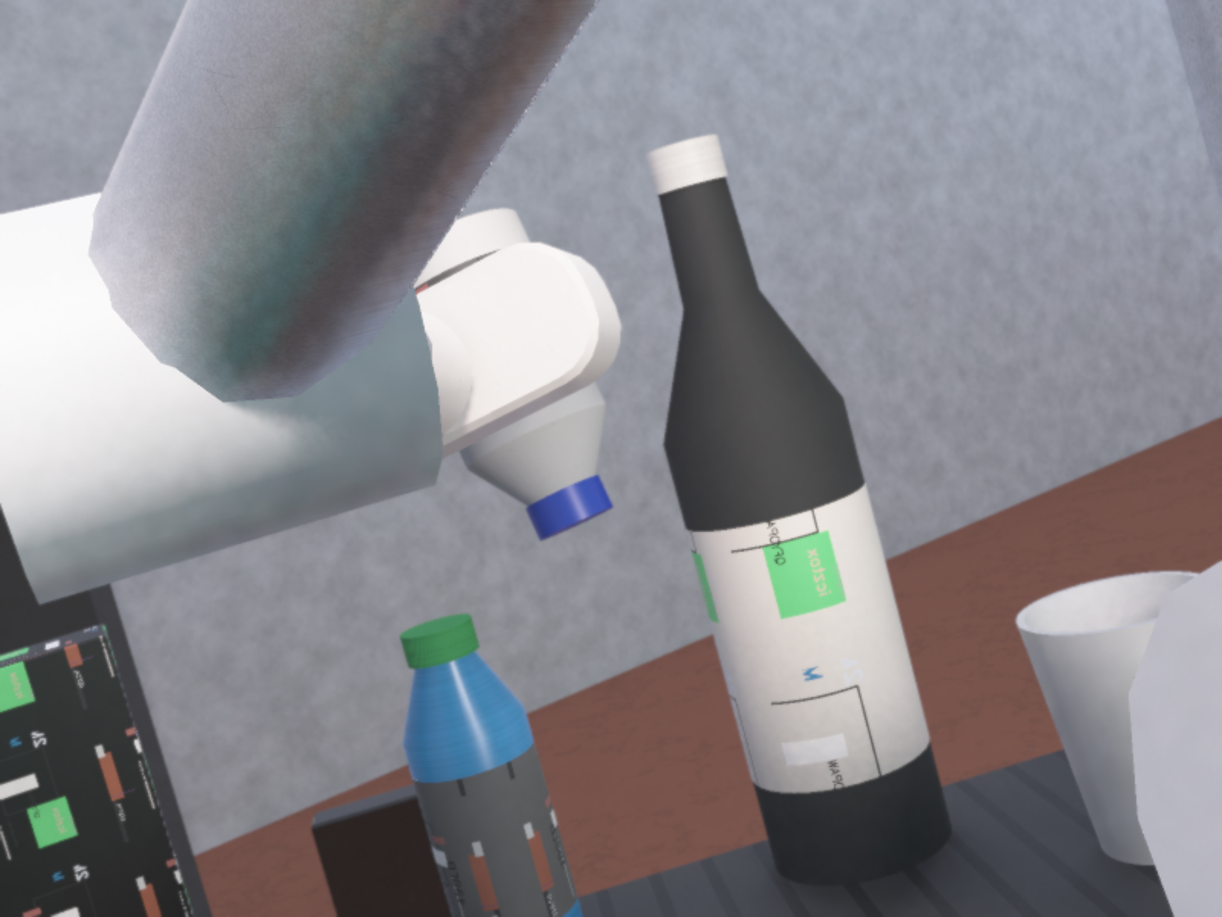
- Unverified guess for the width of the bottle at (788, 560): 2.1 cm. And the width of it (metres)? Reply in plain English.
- My estimate is 0.073 meters.
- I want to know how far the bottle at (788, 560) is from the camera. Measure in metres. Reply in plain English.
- The depth is 0.592 meters.
